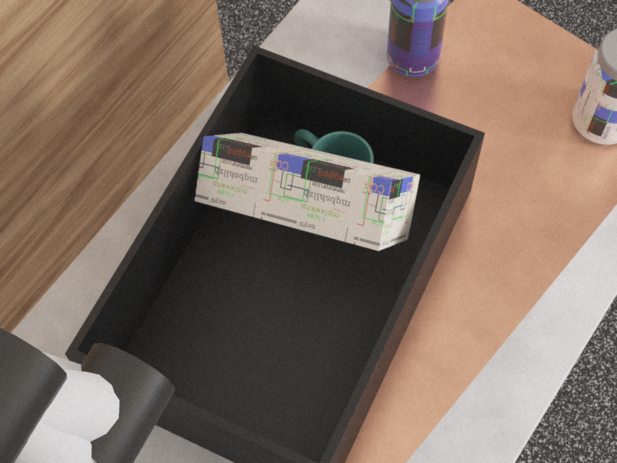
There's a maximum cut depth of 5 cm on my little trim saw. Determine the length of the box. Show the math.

Distance ≈ 102.2 cm
Edges: (199, 166), (412, 215)
Apparent size = √((412 - 199)² + (215 - 166)²) = 219 px
Focal length ≈ 1030 px
Physical size = distance · apparent size / focal length = 102.2 · 219 / 1030 = 21.7 cm
